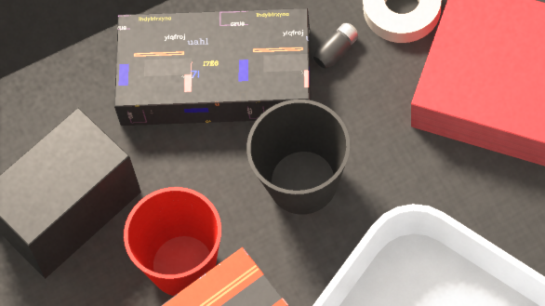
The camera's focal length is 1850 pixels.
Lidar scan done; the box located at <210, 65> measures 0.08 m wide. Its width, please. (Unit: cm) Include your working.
Actual size ≈ 8.0 cm (from the question)
No estimate is needed, so the answer is 8.0 cm.
